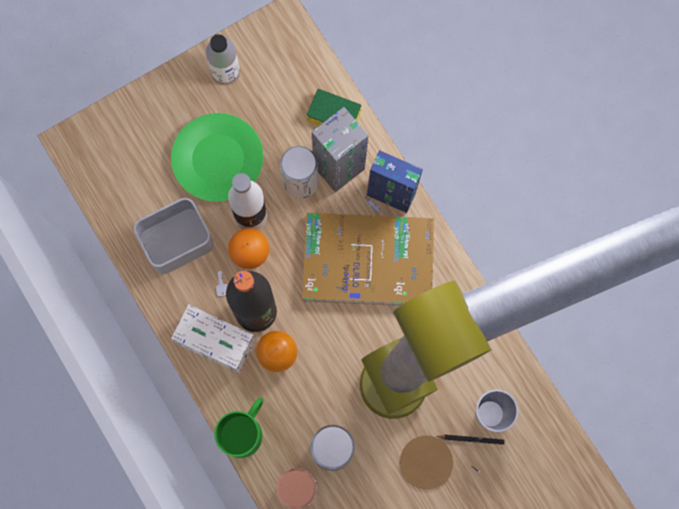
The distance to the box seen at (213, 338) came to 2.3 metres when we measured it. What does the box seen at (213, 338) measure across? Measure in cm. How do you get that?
Depth = 230.0 cm, as given
Edges: (205, 356), (222, 320)
Size in pixels = sqrt((222 - 205)^2 + (356 - 320)^2) = 40 px
Focal length: about 1100 px
Actual size = depth * size in pixels / focal length = 230.0 * 40 / 1100 = 8.4 cm
